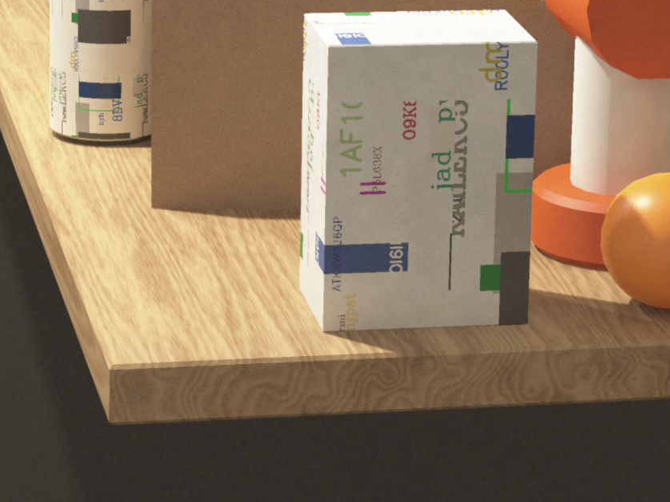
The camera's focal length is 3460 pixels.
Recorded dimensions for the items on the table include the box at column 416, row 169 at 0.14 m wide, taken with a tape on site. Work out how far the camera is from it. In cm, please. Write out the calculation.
True span ~ 14.0 cm, as given
Opposite edges: (302, 168), (532, 172)
Span in pixels = sqrt((532 - 302)**2 + (172 - 168)**2) = 230 px
Depth = focal length * true span / span in pixels = 3460 * 14.0 / 230 = 210.6 cm
